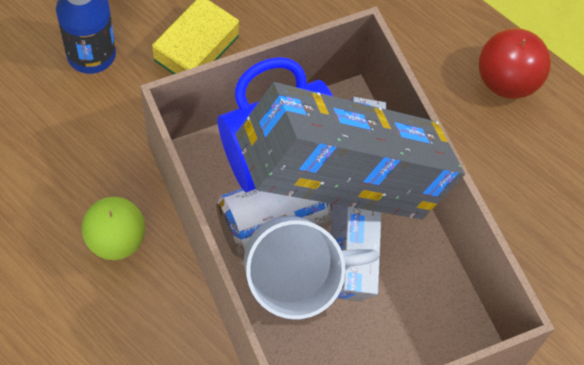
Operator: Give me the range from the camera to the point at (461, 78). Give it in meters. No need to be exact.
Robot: 1.29 m
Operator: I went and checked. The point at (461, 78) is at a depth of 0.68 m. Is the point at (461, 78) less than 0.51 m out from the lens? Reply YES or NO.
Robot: NO
